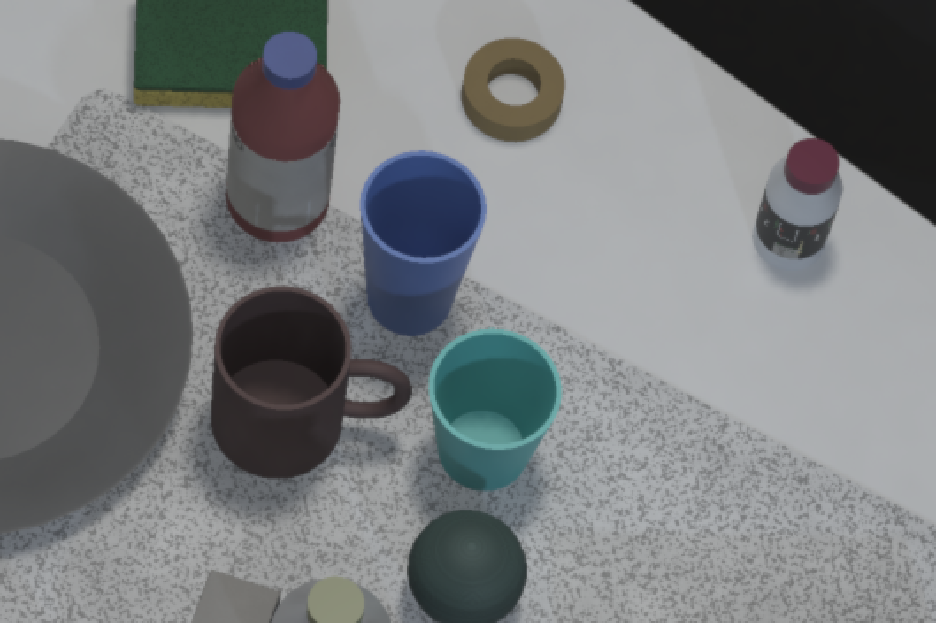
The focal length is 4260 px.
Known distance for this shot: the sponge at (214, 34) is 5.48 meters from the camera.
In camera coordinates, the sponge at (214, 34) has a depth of 5.48 meters.
